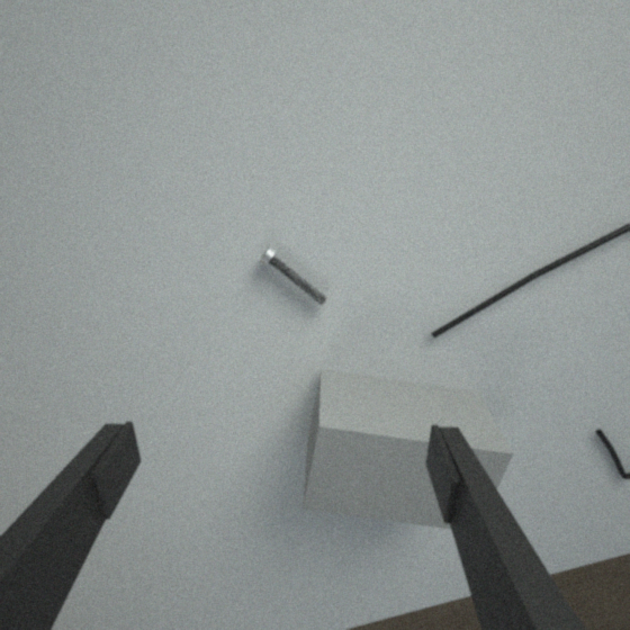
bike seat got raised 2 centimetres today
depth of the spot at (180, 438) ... 28.2 centimetres
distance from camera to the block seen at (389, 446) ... 20.9 centimetres
